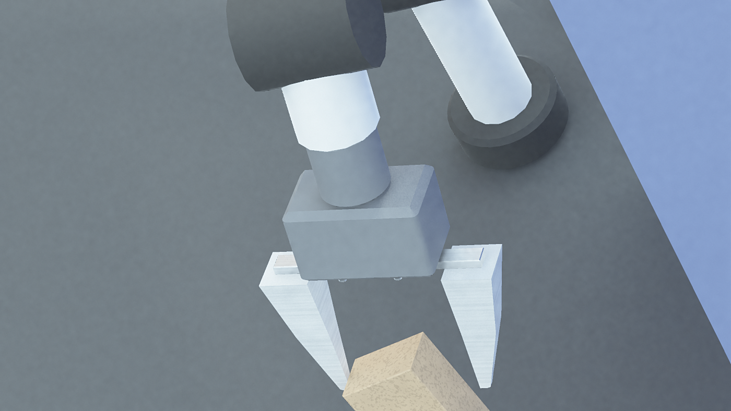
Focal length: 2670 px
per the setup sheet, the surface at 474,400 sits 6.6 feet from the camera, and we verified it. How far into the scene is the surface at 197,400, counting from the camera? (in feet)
7.7
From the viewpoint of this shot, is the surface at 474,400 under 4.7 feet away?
No.
